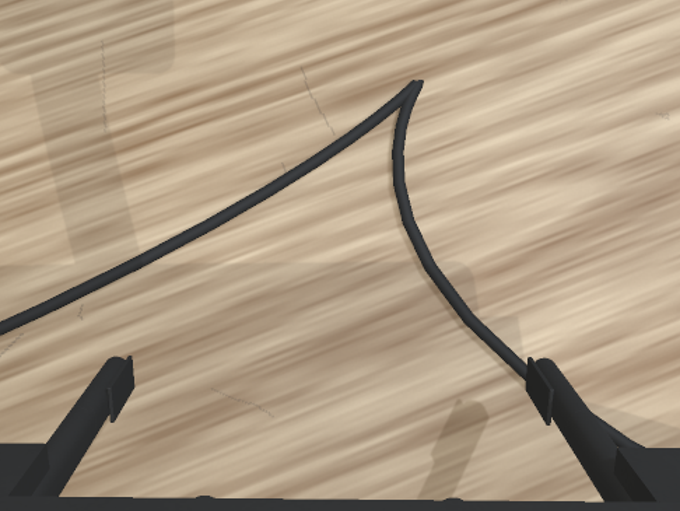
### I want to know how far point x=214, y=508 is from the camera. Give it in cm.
about 8.5 cm

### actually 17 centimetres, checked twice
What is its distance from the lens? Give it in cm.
17 cm

